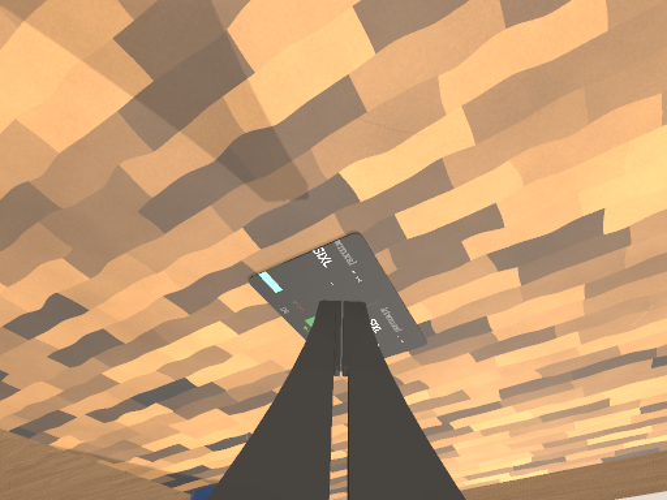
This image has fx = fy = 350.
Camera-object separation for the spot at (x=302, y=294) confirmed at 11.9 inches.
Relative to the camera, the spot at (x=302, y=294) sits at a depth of 11.9 inches.
